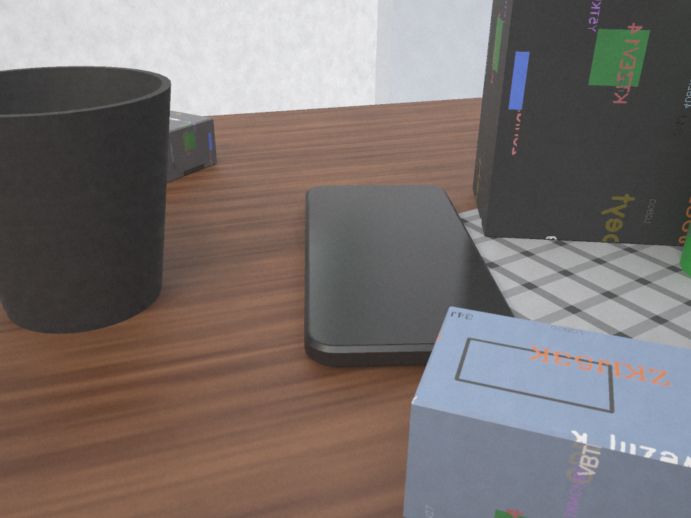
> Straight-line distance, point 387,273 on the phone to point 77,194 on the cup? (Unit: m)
They're about 0.114 metres apart.
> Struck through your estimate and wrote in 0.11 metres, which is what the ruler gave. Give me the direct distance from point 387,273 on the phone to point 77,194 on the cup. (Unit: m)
It's 0.11 metres.
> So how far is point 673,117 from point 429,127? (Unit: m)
I get 0.222 metres.
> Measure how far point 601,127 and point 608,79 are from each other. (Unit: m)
Straight line: 0.019 metres.
